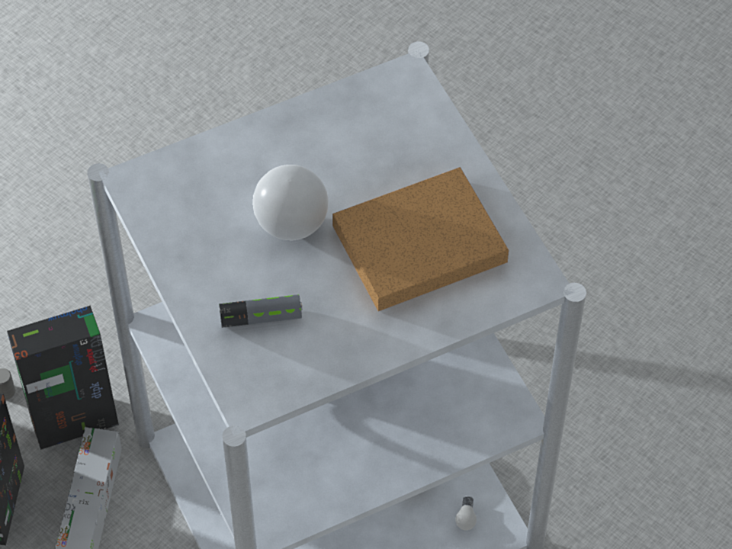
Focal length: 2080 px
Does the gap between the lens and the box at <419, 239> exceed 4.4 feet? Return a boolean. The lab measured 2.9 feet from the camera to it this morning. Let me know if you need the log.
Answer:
False
